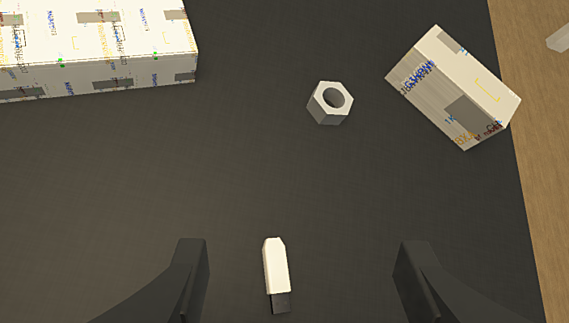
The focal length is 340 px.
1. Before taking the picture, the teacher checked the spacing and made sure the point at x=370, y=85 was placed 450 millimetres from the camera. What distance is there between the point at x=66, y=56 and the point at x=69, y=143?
I get 76 millimetres.
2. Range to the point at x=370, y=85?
That's 450 millimetres.
